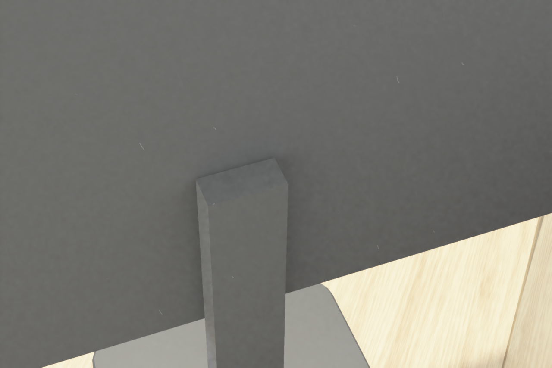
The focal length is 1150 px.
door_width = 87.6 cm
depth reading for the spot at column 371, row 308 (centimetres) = 102.5
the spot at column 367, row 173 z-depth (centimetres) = 81.4
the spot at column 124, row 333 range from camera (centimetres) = 84.4
